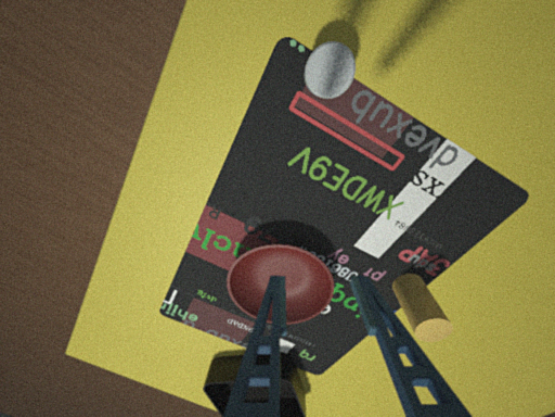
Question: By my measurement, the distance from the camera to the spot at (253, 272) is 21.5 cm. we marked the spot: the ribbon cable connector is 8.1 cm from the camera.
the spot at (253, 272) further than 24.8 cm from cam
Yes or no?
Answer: no

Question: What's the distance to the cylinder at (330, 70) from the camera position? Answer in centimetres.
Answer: It's 12.3 cm away.

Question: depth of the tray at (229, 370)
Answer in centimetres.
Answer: It's 26.7 cm away.

